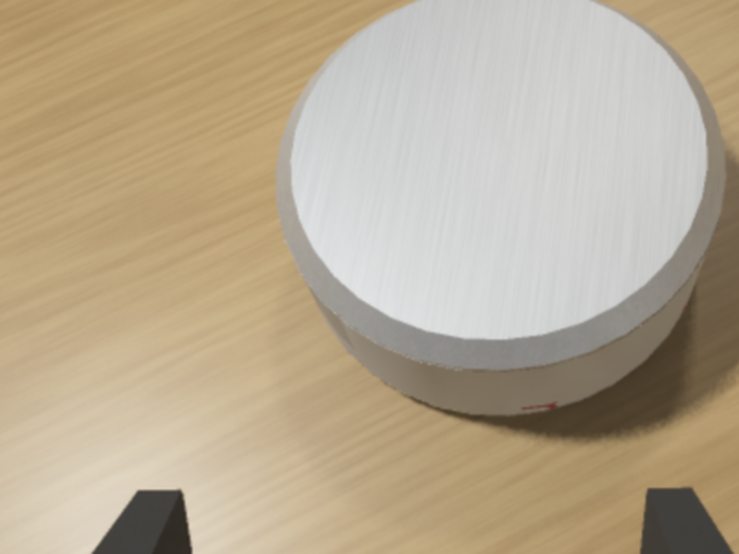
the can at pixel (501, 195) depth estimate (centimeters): 17
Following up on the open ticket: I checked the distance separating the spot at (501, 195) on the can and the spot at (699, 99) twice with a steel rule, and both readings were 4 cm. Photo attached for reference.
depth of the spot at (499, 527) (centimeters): 17
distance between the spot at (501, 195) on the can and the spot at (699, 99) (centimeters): 4
